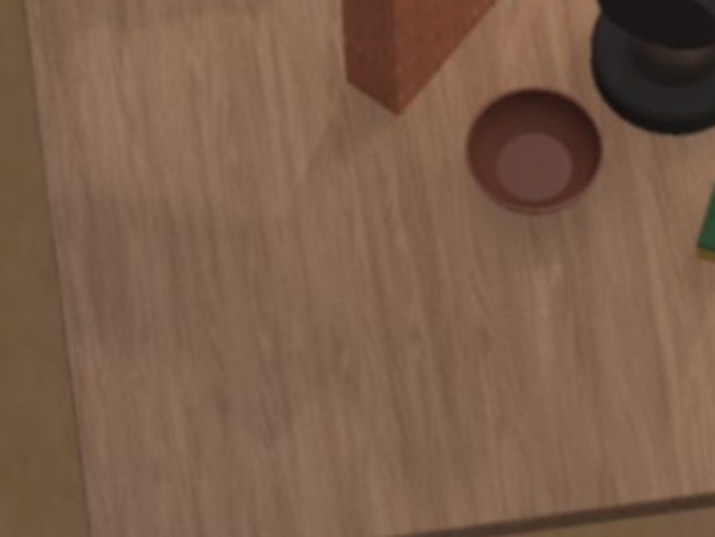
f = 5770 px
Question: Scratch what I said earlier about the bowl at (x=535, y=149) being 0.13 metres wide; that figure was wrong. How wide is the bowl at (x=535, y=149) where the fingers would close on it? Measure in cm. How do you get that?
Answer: Distance from the camera ~ 471.4 cm
Opposite edges: (465, 150), (603, 150)
Size in the image = 603 - 465 = 138 px
Real size = distance from the camera * size in the image / focal length = 471.4 * 138 / 5770 = 11.3 cm
